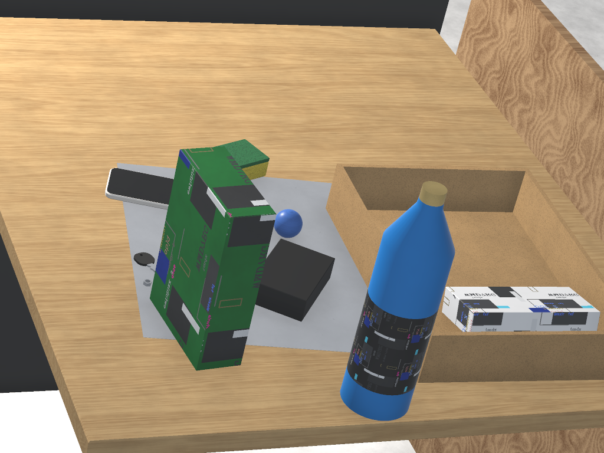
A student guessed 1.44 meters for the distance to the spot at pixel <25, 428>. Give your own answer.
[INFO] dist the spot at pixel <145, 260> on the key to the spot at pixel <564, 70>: 0.86 meters
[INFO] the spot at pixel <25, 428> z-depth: 3.42 meters
